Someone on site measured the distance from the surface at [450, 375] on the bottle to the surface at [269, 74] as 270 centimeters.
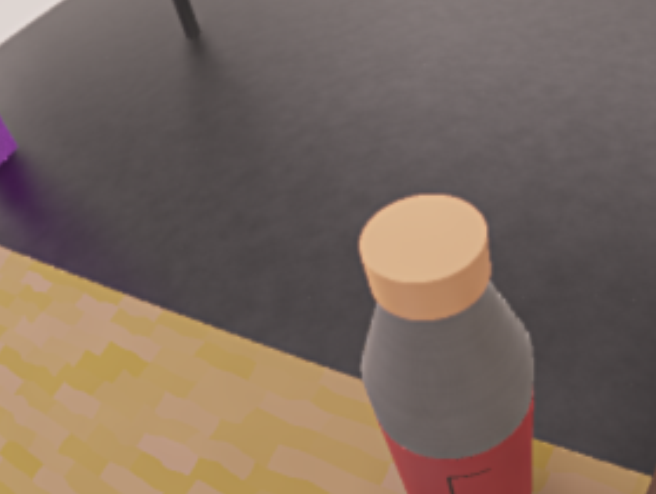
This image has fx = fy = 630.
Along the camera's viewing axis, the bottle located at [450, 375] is 18.6 centimeters out.
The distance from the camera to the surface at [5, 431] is 43.5 centimeters.
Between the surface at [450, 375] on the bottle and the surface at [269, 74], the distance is 270 centimeters.
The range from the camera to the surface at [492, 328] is 18.7 centimeters.
